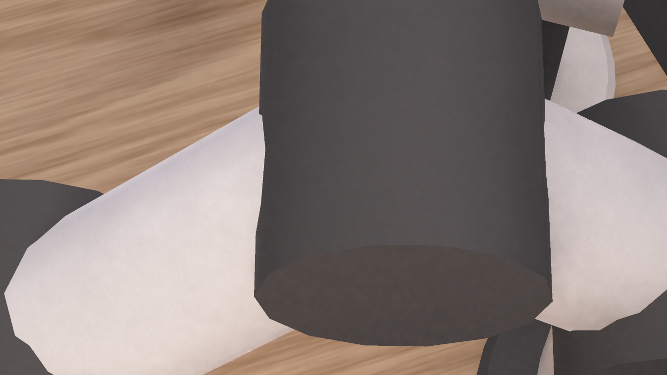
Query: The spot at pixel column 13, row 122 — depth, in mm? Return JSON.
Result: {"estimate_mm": 906}
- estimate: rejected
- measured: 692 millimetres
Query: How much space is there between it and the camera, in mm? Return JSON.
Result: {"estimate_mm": 692}
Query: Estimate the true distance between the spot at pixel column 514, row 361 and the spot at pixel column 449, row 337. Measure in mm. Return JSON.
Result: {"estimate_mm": 168}
